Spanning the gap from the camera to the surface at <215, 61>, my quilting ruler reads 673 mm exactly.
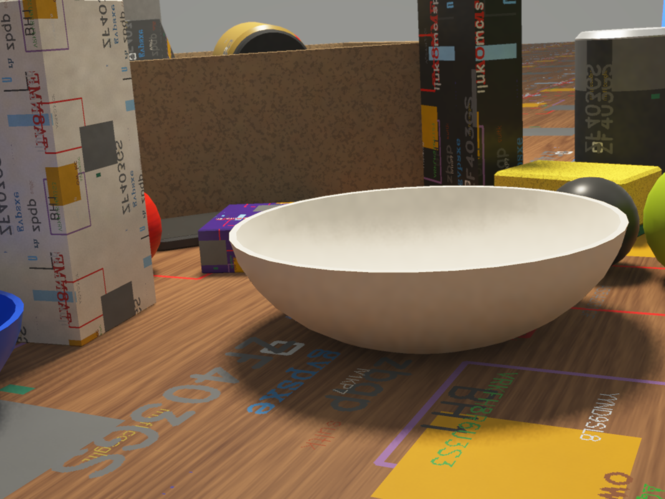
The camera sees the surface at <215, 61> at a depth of 673 mm.
